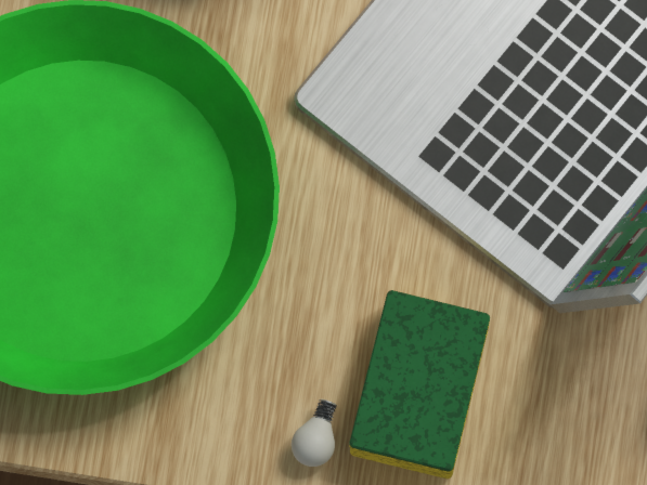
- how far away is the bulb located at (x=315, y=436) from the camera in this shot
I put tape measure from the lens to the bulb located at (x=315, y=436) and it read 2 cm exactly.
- That 2 cm doesn't fit this picture. I'd estimate 229 cm.
